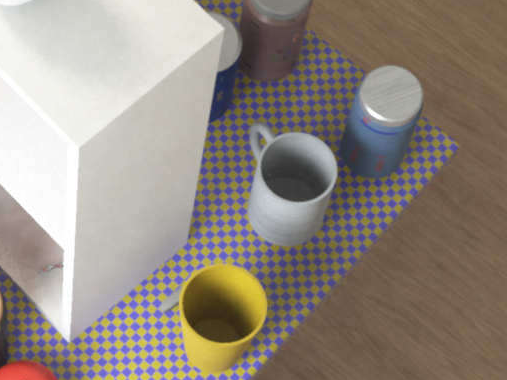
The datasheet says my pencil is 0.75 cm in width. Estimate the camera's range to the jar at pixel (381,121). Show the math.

True span ≈ 6.2 cm
Opposite edges: (350, 111), (413, 132)
Span in pixels = √((413 - 350)² + (132 - 111)²) = 66 px
Focal length ≈ 2160 px
Depth = focal length · true span / span in pixels = 2160 · 6.2 / 66 = 202.9 cm
